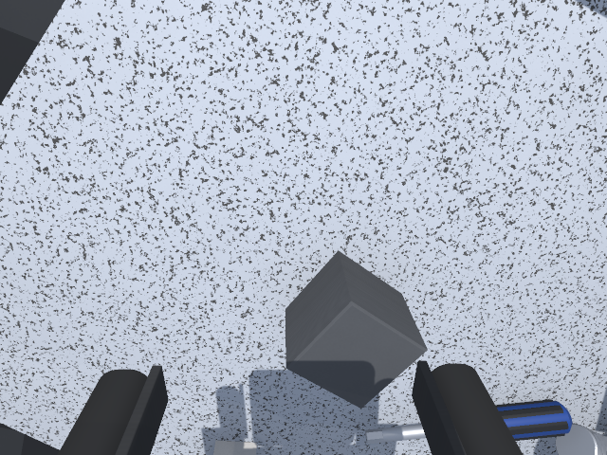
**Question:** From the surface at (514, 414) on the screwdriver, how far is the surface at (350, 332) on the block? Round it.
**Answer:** 6 inches or so.

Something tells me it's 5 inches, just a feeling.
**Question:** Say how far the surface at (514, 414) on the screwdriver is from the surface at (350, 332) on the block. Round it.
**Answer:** Just about 6 inches.

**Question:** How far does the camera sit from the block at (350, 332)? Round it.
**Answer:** About 6 inches from the camera.

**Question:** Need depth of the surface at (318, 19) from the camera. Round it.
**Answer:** It's 6 inches away.

